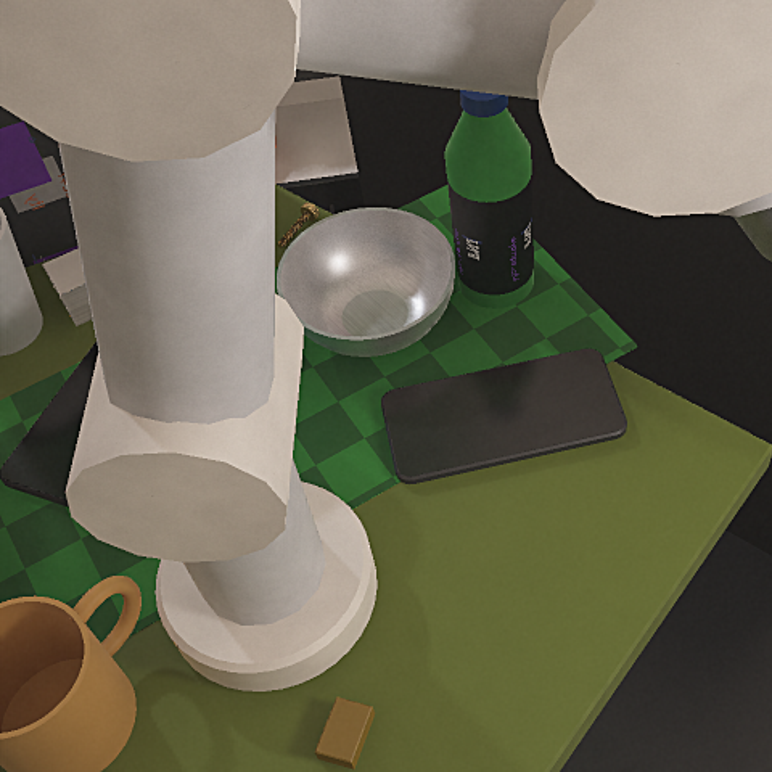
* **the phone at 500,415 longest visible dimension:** 0.157 m.
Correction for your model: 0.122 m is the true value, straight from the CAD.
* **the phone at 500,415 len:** 0.122 m.
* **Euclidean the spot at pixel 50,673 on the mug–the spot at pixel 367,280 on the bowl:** 0.269 m.
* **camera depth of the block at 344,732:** 0.486 m.
